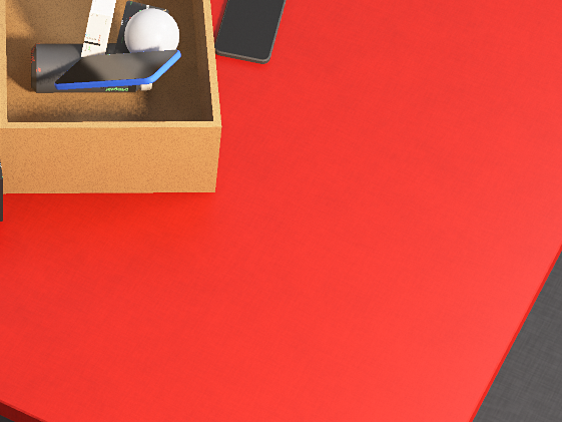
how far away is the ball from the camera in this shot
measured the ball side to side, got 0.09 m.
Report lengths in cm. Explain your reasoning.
True span ~ 9.0 cm (as stated)
Edge pixels: (125, 32), (178, 28)
Apparent span = sqrt((178 - 125)**2 + (32 - 28)**2) = 53 px
Focal length ~ 2590 px
Distance = focal length * true span / apparent span = 2590 * 9.0 / 53 = 439.8 cm
